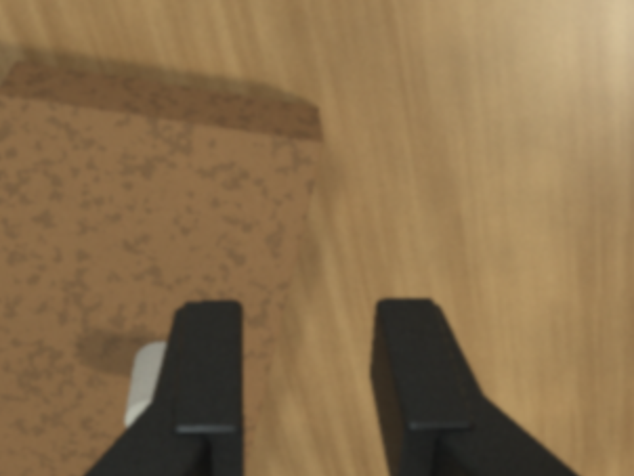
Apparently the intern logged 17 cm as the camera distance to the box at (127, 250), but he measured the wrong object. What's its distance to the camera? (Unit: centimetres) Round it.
About 24 cm
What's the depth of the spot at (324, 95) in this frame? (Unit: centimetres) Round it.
About 24 cm
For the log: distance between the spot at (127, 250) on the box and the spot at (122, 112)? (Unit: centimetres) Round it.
About 4 cm
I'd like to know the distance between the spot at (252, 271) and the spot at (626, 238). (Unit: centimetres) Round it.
About 12 cm
